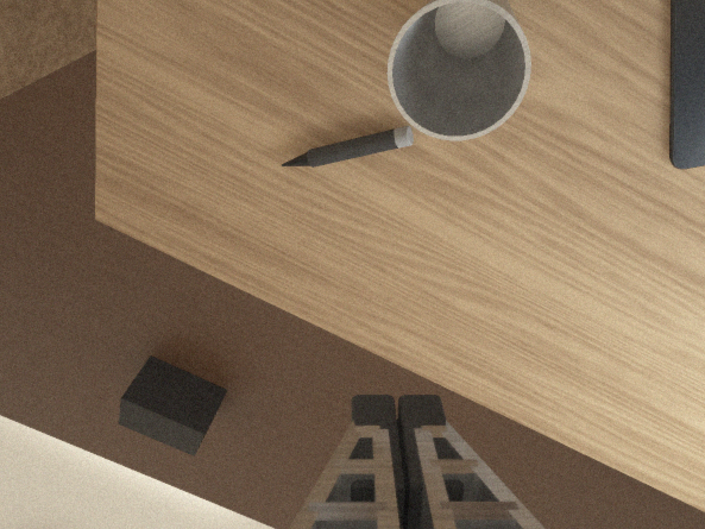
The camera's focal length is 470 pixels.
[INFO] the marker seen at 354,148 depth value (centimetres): 41.9
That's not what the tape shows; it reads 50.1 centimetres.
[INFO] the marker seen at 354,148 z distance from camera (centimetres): 50.1
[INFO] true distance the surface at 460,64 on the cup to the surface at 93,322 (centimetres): 316.7
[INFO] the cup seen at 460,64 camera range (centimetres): 42
